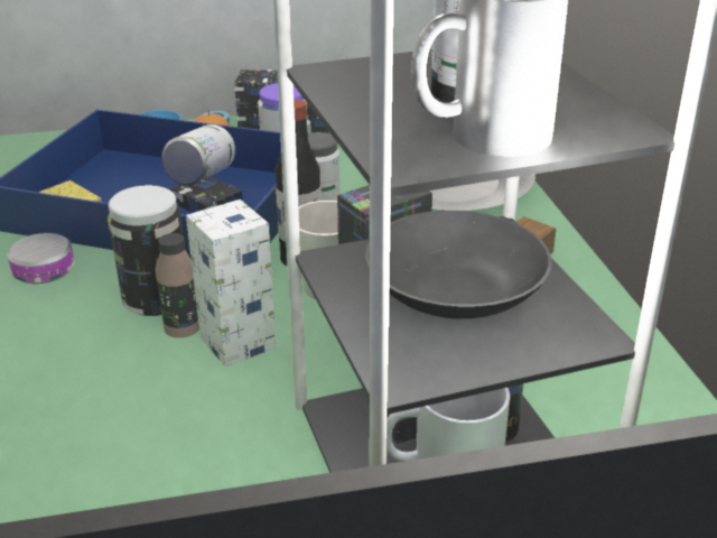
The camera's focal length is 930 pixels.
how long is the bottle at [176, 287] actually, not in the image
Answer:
close to 5.3 inches
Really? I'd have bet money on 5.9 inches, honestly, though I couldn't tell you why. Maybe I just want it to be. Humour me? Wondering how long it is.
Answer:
I make the bottle at [176, 287] about 5.3 inches.
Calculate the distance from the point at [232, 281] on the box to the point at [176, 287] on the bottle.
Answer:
Looks like 3.9 inches.
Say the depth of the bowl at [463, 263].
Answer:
Close to 35.7 inches.
